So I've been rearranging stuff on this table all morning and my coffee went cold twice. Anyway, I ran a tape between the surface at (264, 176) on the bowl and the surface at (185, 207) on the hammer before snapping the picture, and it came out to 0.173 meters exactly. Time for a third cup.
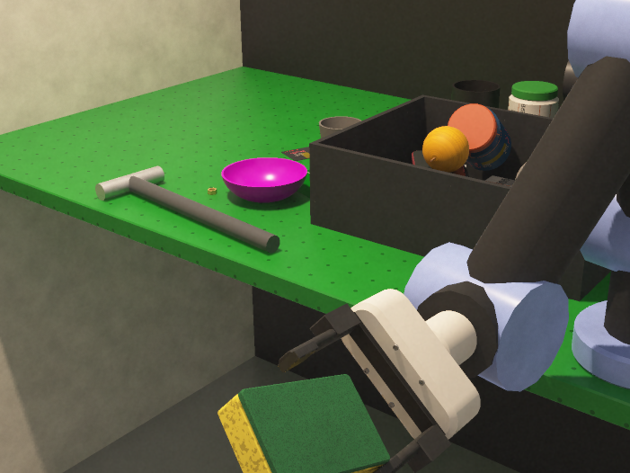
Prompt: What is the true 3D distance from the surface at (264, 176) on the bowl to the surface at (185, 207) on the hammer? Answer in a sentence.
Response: The vector from the surface at (264, 176) on the bowl to the surface at (185, 207) on the hammer has a length of 0.173 meters.

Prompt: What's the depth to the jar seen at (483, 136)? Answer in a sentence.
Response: The camera sees the jar seen at (483, 136) at a depth of 1.292 meters.

